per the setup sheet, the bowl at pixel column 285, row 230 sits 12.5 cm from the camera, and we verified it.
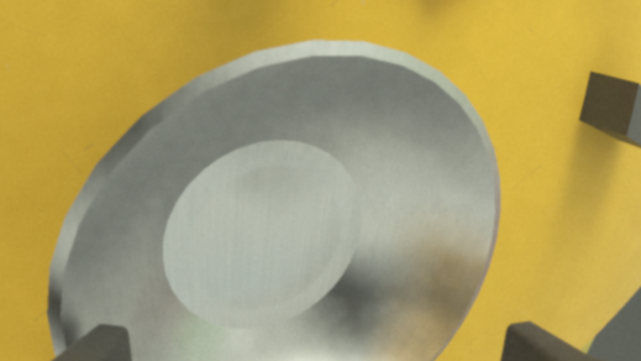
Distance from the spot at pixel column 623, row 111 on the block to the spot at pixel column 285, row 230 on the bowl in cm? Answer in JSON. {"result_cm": 19}
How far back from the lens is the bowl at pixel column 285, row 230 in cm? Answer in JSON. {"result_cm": 12.5}
